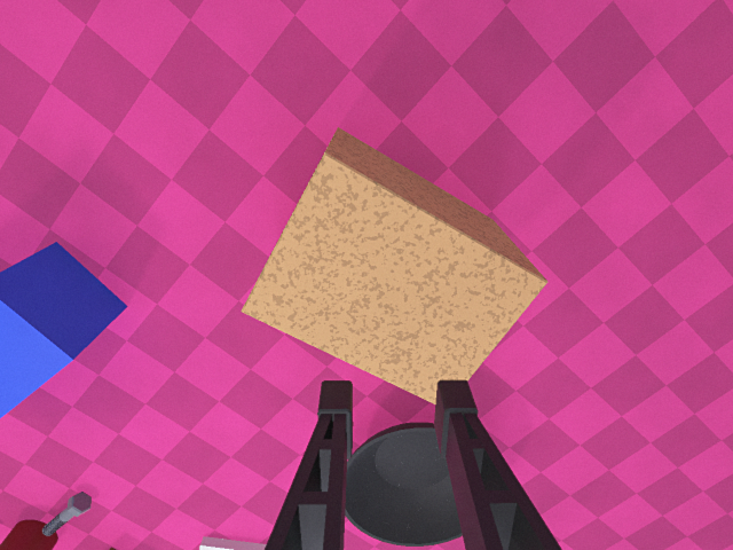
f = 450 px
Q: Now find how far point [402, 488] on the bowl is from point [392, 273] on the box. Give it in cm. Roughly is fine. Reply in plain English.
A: The Euclidean distance from point [392, 273] on the box to point [402, 488] on the bowl measures 25 centimetres.
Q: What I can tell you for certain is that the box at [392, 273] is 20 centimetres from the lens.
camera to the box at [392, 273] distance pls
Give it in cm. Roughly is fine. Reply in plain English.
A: The distance from the camera to the box at [392, 273] is 20 centimetres.
